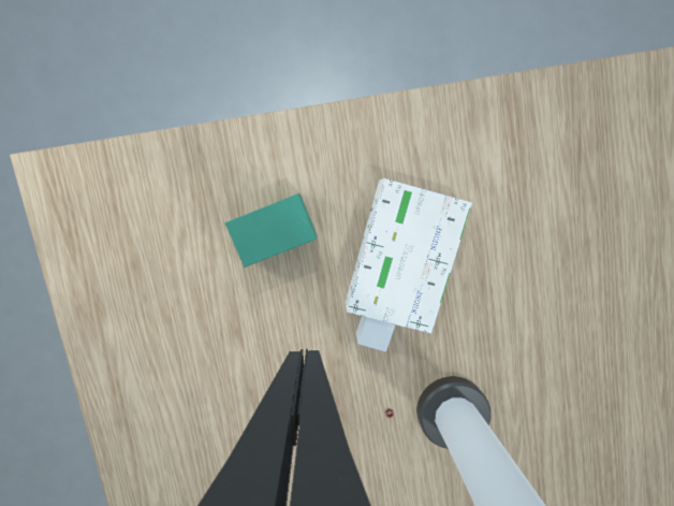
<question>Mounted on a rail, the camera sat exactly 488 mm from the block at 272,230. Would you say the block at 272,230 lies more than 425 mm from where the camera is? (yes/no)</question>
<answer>Yes</answer>
